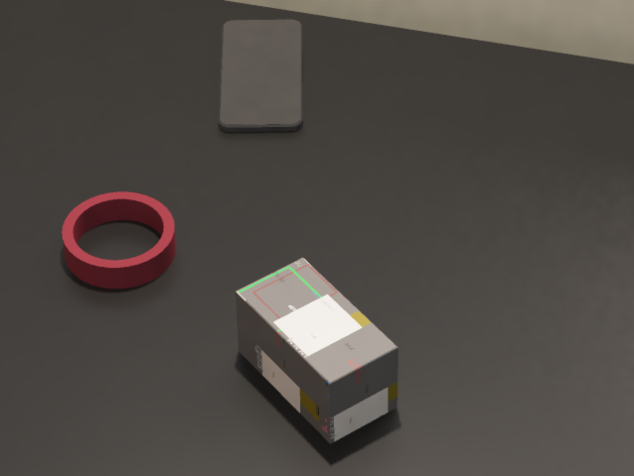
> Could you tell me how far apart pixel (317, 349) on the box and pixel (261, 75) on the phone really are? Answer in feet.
1.4 feet
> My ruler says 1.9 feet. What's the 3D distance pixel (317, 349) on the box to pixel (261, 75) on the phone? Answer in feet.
1.9 feet
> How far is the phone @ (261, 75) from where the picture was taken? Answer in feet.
9.6 feet
